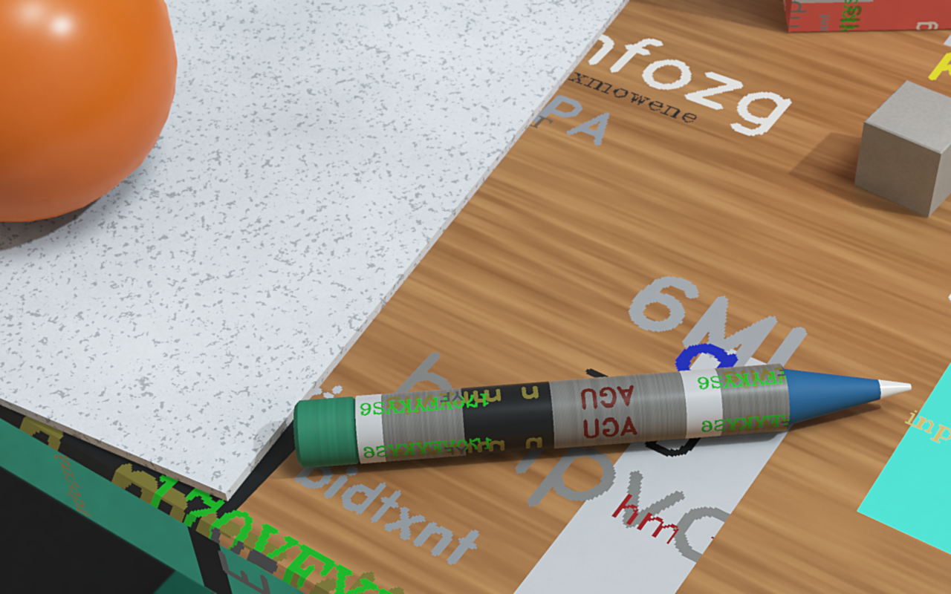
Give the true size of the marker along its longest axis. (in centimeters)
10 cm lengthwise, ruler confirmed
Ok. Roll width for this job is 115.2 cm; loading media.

10

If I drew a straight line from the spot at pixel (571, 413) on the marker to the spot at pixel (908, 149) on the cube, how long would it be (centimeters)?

8.6

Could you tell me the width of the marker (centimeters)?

1.1

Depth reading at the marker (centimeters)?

25.2

